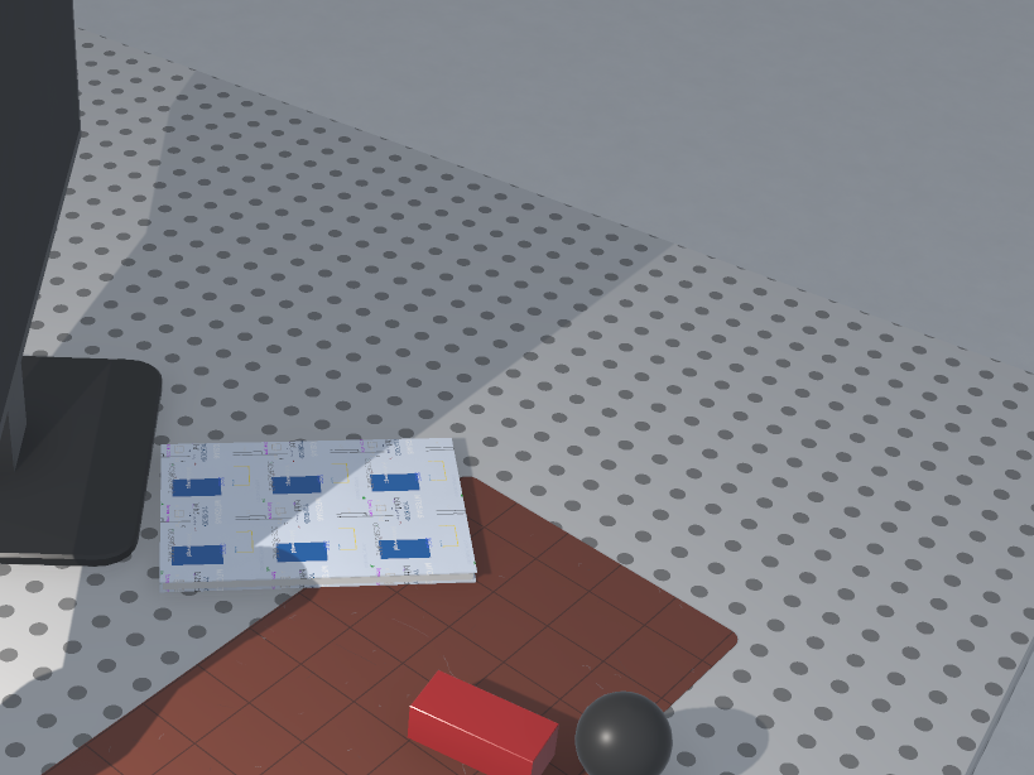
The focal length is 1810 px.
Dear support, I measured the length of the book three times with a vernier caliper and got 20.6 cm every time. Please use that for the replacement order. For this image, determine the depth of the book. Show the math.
True size ≈ 20.6 cm (from the question)
Opposite edges: (161, 518), (464, 508)
Size in the image = √((464 − 161)² + (518 − 508)²) = 303 px
Depth = focal length × true size ÷ size in the image = 1810 × 20.6 ÷ 303 = 123.1 cm
